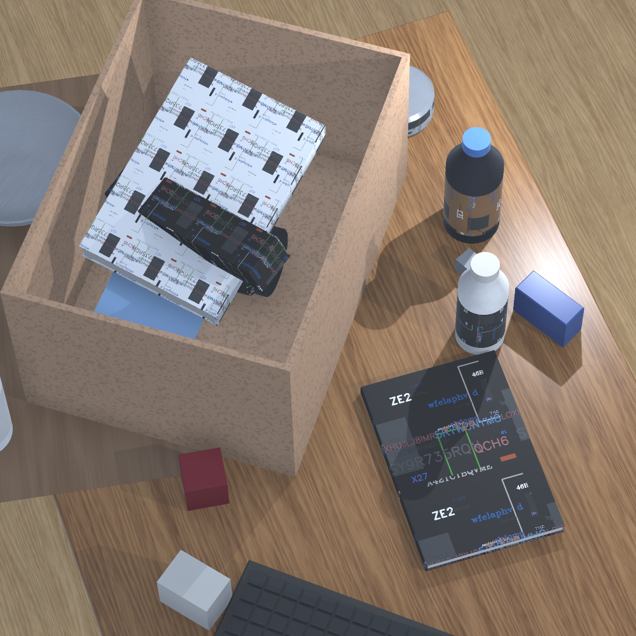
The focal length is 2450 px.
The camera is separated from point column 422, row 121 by 2.75 m.
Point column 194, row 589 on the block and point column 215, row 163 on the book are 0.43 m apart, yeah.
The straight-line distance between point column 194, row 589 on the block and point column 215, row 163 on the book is 0.43 m.
